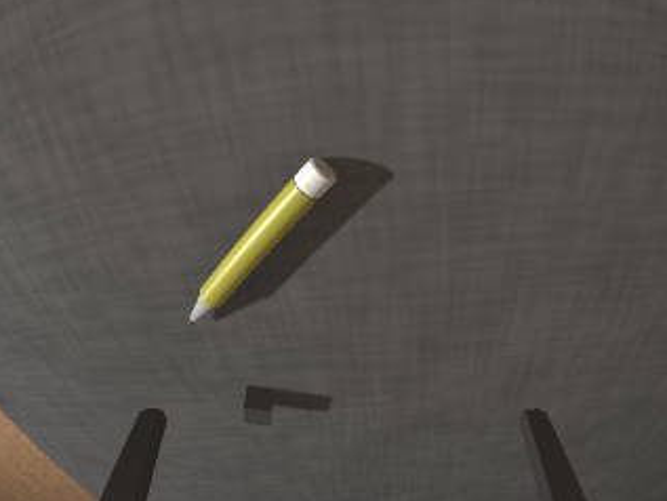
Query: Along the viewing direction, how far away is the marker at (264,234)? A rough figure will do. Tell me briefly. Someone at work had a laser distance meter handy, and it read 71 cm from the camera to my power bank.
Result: 21 cm from the camera.
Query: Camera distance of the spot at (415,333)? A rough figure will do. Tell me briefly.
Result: The camera is 26 cm from the spot at (415,333).
